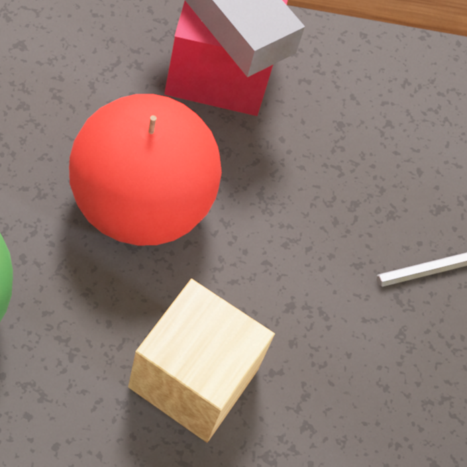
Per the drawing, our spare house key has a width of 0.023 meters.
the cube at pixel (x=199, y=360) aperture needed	0.042 meters
